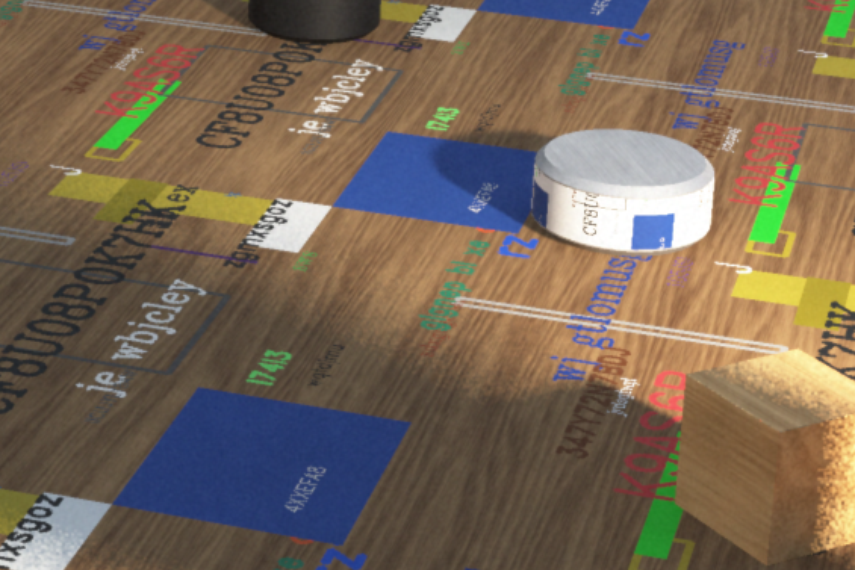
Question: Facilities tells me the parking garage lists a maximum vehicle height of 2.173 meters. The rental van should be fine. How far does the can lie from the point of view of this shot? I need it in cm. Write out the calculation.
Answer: Physical size ≈ 8.4 cm
Edge pixels: (532, 185), (712, 199)
Apparent size = sqrt((712 - 532)^2 + (199 - 185)^2) = 181 px
Focal length ≈ 3030 px
Distance from the camera = focal length * physical size / apparent size = 3030 * 8.4 / 181 = 140.6 cm
